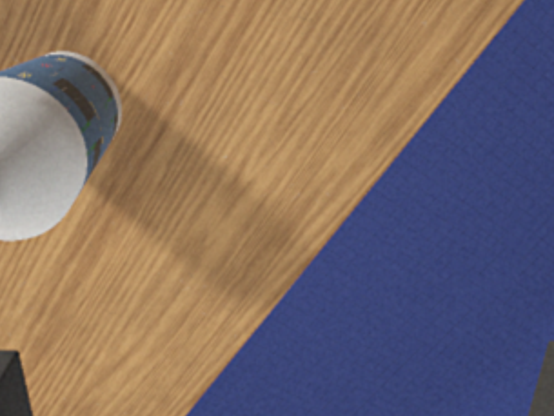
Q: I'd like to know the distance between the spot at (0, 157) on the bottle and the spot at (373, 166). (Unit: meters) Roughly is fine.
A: 0.24
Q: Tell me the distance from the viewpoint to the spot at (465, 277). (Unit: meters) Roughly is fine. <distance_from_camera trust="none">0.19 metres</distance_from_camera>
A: 1.45
